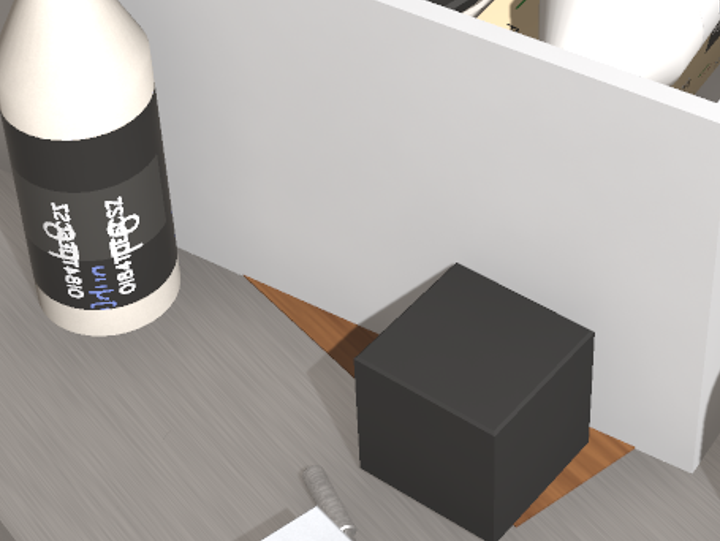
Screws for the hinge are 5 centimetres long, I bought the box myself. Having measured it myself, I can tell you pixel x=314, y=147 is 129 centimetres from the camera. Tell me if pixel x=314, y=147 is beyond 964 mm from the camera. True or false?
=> true
